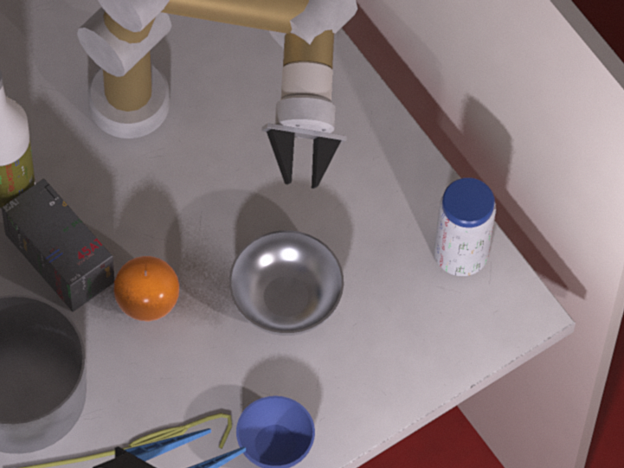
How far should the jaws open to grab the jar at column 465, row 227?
Somewhere near 0.07 m.
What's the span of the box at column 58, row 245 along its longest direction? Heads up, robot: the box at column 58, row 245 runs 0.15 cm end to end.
That 0.15 cm doesn't fit this picture. I'd estimate 0.15 m.
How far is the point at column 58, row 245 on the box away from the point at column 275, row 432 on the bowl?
About 0.35 m, straight-line.
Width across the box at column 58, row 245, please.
0.08 m or so.
